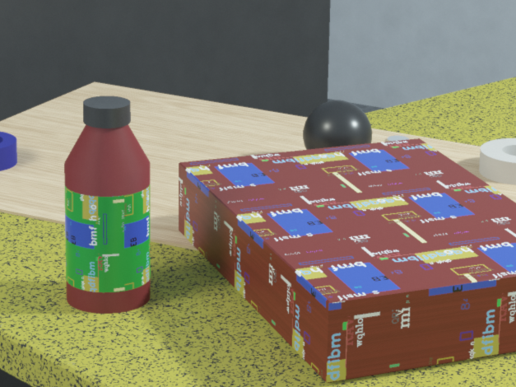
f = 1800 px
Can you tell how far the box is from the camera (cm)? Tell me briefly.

114.9cm.

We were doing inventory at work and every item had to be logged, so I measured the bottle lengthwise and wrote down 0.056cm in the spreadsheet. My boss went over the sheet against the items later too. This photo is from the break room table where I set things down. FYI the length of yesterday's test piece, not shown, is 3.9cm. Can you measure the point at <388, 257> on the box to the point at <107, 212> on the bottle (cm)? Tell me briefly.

Straight line: 18.3cm.

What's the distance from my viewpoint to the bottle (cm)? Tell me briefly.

Around 115.5cm.

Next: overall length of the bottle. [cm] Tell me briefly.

About 14.2cm, going by the photo. Is 0.056cm a typo?

